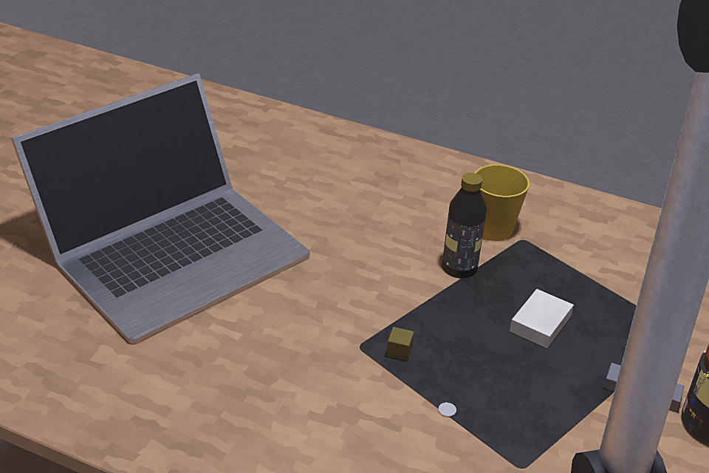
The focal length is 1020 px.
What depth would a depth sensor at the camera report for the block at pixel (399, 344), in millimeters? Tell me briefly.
I'd say 1409 mm.

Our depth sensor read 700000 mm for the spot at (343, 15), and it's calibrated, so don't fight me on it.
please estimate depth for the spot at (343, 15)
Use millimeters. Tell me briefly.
I think there's been a mix-up: it looks like 3648 mm, not 700000 mm.

